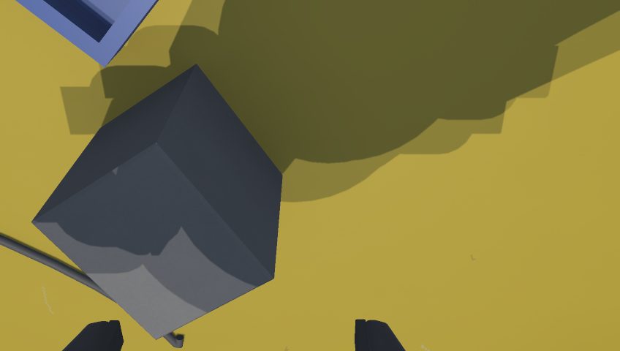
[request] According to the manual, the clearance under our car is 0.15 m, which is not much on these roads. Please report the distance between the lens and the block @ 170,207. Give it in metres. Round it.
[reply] approx. 0.14 m
